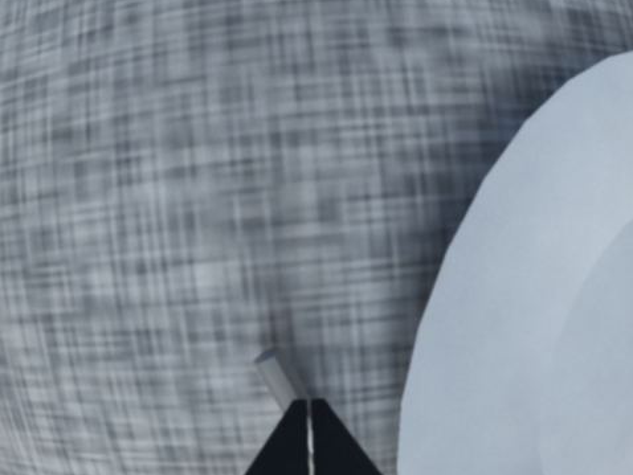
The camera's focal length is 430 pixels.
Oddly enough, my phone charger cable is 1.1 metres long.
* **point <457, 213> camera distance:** 0.113 metres
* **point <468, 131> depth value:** 0.111 metres
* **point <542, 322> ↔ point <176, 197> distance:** 0.106 metres
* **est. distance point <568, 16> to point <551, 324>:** 0.098 metres
